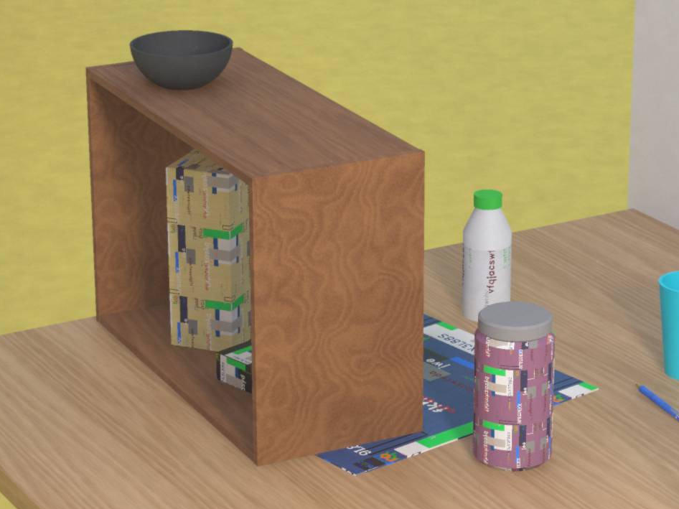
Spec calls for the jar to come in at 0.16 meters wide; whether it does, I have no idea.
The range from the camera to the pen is 2.3 meters.
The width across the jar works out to 0.07 meters.
